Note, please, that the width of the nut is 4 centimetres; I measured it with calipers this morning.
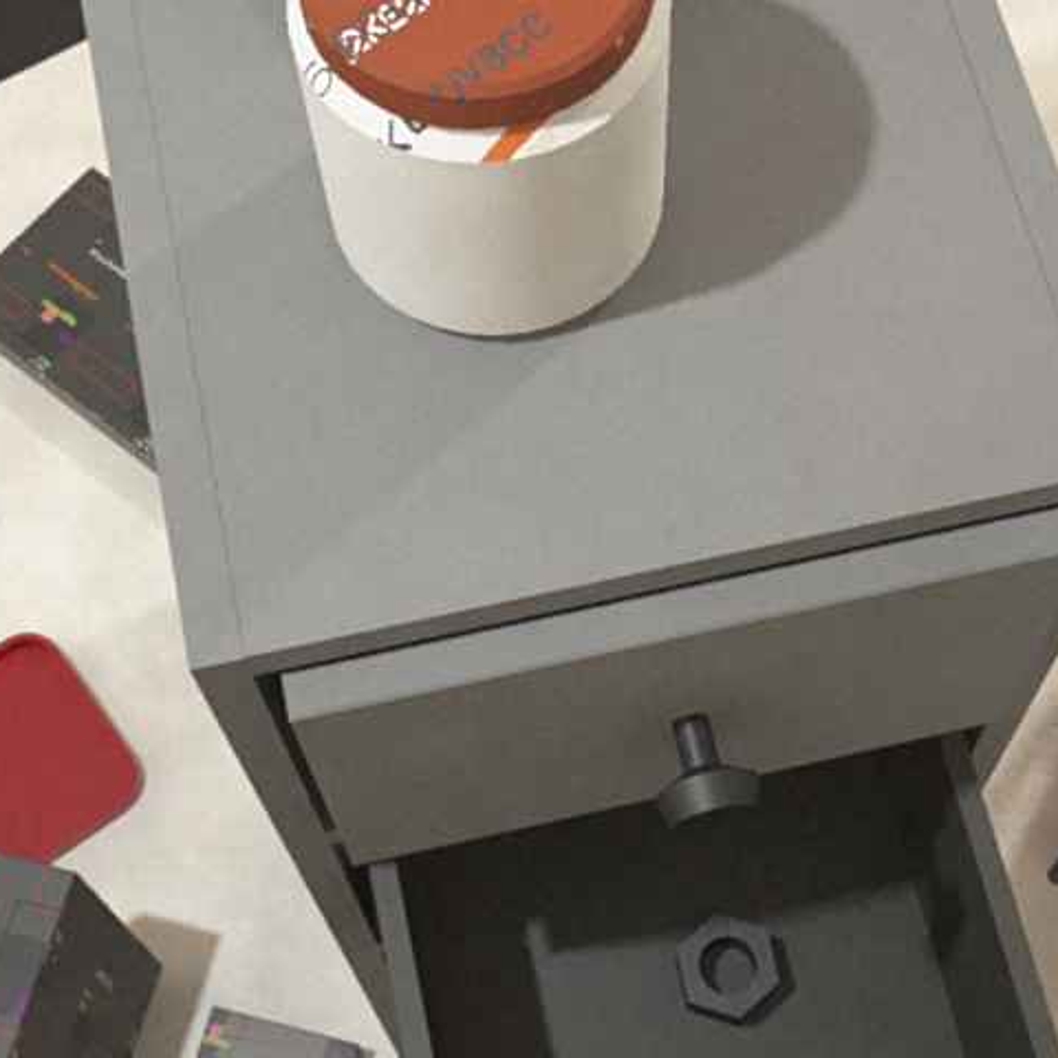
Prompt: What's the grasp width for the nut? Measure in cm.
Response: 4 centimetres

